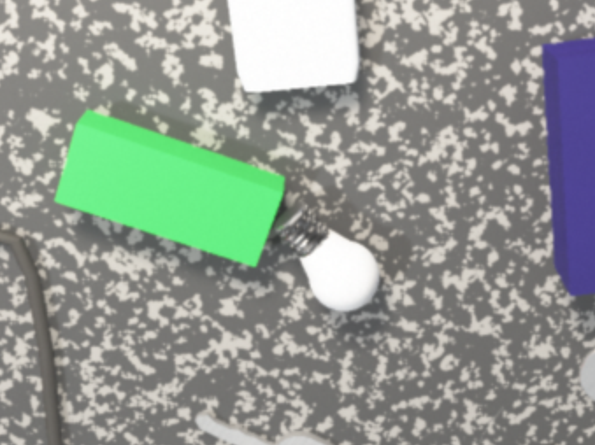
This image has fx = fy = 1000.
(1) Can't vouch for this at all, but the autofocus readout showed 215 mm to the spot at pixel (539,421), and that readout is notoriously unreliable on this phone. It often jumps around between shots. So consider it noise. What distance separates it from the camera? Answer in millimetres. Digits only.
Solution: 375
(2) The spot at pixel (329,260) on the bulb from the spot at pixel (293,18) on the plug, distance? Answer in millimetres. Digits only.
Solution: 79
